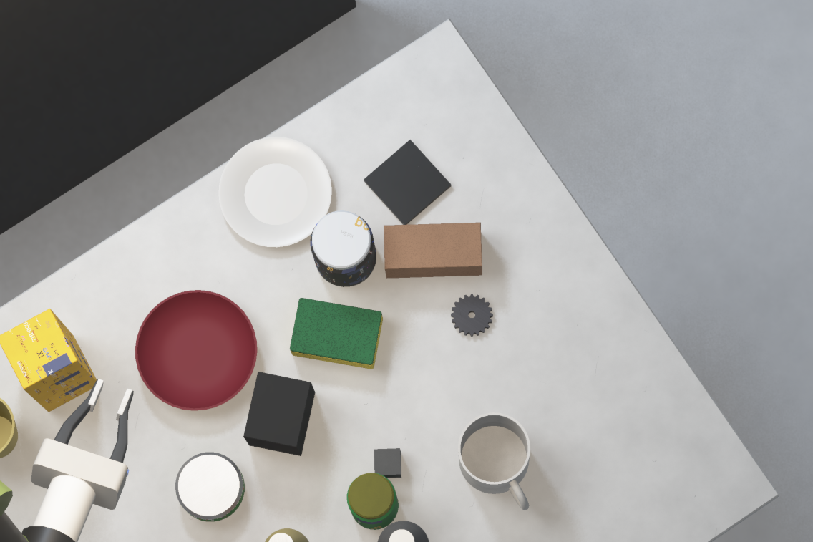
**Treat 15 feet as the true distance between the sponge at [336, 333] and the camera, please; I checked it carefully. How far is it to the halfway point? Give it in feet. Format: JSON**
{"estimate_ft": 7.5}

